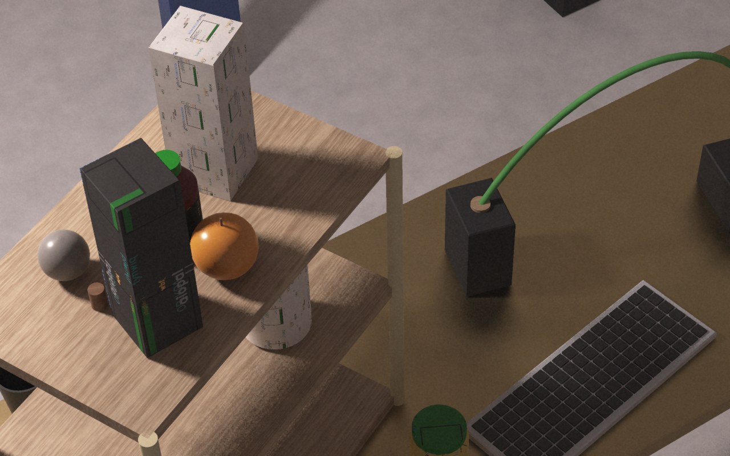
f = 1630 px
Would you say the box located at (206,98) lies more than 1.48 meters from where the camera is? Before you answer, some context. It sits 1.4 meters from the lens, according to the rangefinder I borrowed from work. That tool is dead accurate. no
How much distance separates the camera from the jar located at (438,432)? It's 1.69 meters away.
